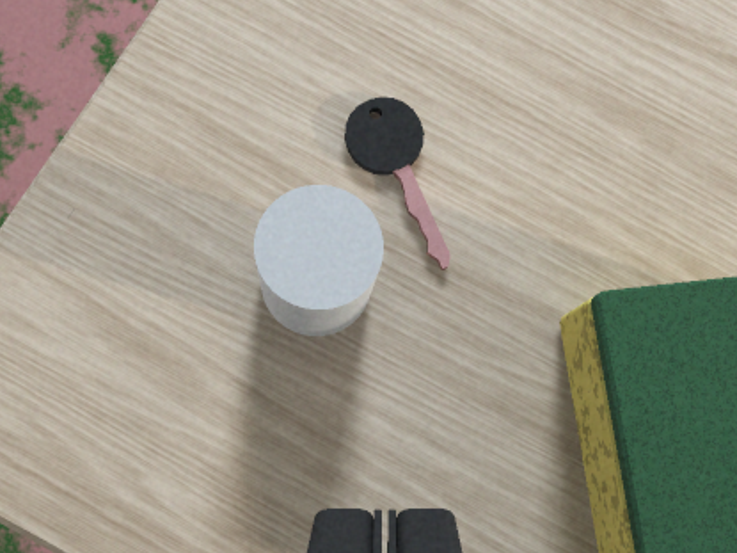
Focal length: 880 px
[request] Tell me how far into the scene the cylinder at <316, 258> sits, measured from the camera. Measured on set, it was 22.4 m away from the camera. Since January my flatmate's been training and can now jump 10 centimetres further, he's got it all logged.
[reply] That 22.4 m doesn't fit this picture. I'd estimate 22.4 centimetres.
